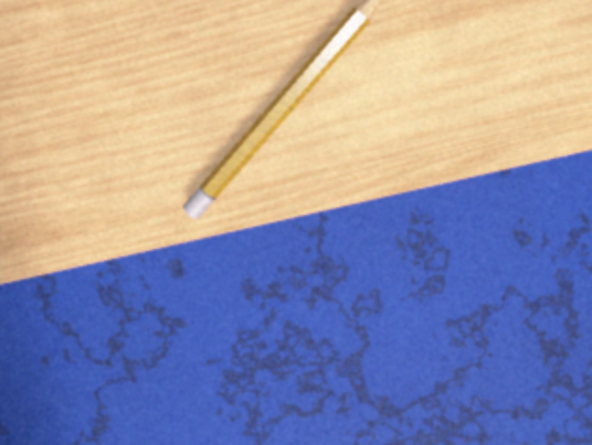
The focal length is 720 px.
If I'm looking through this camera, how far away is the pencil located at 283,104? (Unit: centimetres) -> Approximately 32.8 cm
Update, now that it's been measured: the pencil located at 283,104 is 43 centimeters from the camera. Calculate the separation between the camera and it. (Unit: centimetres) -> 43 cm
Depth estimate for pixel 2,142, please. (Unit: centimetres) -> Approximately 47.1 cm
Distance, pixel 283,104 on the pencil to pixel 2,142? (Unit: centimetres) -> Approximately 18.7 cm
